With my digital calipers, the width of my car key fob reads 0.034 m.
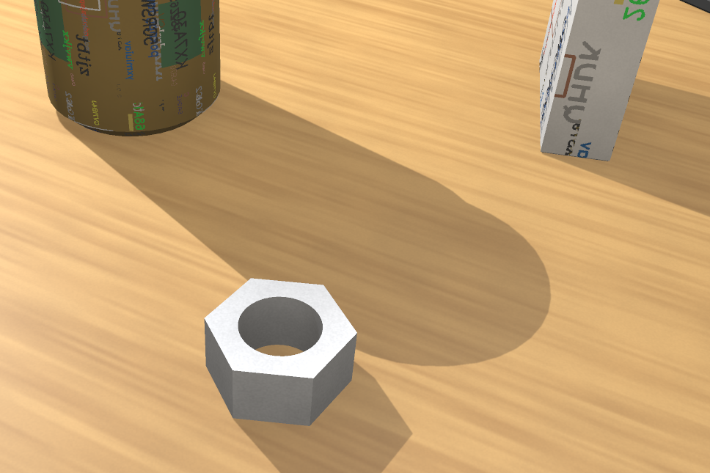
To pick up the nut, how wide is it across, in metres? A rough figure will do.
0.04 m.

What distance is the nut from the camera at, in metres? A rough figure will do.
0.26 m.

